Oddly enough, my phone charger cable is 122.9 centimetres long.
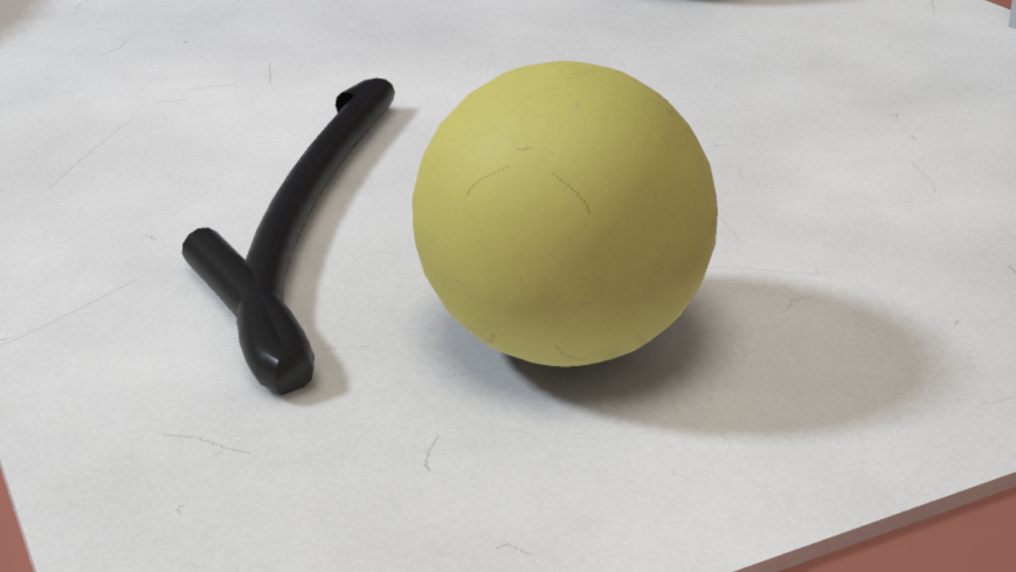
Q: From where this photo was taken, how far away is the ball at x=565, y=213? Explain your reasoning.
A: True span ≈ 4.1 cm
Opposite edges: (413, 213), (717, 213)
Span in the image = 717 - 413 = 304 px
Focal length ≈ 1480 px
Depth = focal length · true span / span in the image = 1480 · 4.1 / 304 = 20.0 cm
